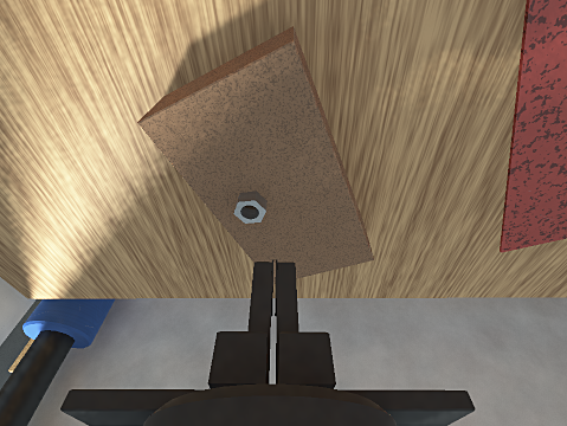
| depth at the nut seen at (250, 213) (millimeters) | 189 |
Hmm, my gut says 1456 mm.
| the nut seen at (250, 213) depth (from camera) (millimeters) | 189 |
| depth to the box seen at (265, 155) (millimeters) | 164 |
